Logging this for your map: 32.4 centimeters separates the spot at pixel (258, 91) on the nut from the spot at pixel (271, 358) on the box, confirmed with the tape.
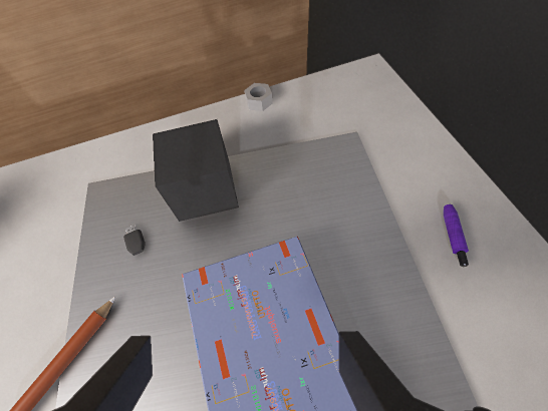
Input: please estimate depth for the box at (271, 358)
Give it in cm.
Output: 22.1 centimeters
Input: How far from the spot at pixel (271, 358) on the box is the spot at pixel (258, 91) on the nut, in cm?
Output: 32.4 centimeters
